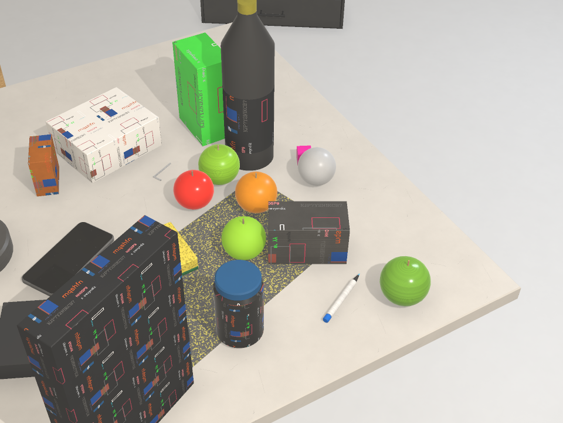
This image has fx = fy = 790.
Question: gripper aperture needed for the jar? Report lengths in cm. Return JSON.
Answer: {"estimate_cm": 6.7}

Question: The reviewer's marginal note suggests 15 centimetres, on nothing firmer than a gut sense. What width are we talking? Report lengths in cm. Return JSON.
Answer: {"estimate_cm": 6.7}

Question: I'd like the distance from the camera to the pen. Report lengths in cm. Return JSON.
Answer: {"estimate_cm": 118.9}

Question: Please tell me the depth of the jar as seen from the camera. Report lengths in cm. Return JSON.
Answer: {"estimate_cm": 106.1}

